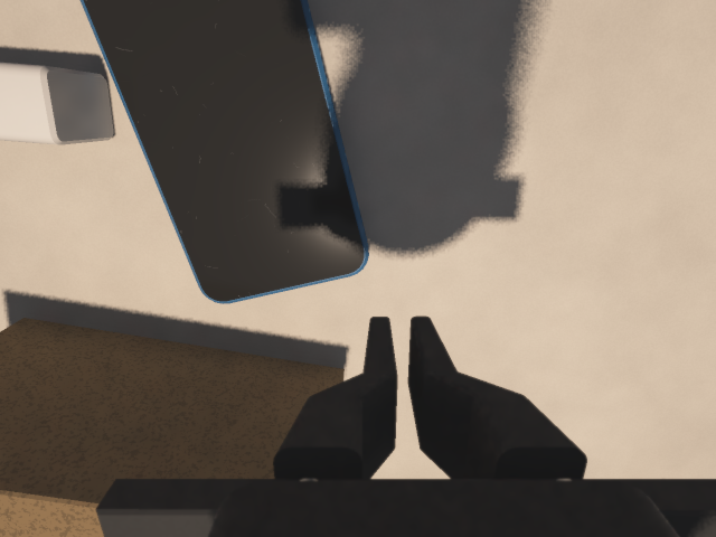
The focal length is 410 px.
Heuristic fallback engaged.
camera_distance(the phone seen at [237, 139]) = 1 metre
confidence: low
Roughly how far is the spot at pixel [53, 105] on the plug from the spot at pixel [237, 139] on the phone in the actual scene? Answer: 0.058 metres or so.
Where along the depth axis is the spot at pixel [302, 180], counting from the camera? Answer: I'd estimate 0.164 metres.
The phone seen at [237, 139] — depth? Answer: 0.159 metres.
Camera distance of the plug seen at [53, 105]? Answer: Maybe 0.132 metres.
